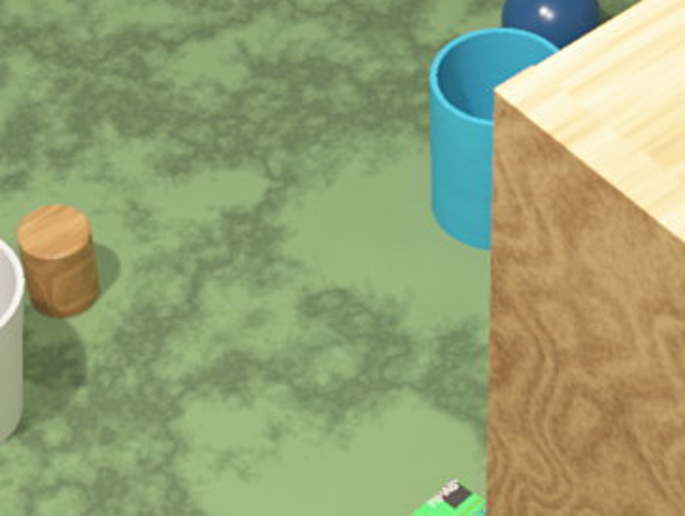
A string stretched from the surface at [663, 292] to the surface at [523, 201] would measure 6.2 cm.
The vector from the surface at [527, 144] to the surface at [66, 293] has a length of 58.9 cm.
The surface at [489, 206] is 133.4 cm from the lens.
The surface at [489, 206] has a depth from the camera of 133.4 cm.
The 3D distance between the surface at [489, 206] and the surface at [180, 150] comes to 18.8 cm.
